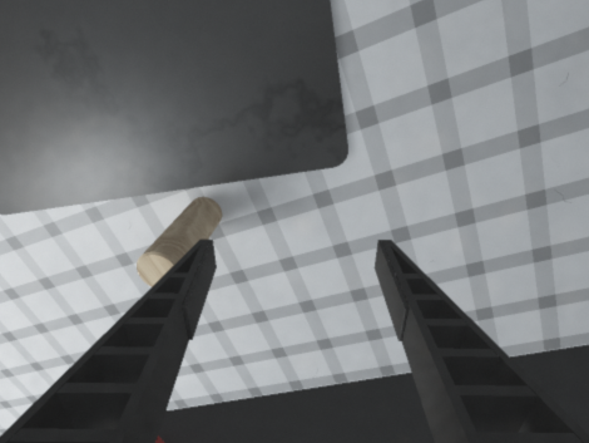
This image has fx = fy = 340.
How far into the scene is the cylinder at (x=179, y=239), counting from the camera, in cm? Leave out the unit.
21.1

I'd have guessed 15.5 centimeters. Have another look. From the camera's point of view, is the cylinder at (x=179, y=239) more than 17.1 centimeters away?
yes

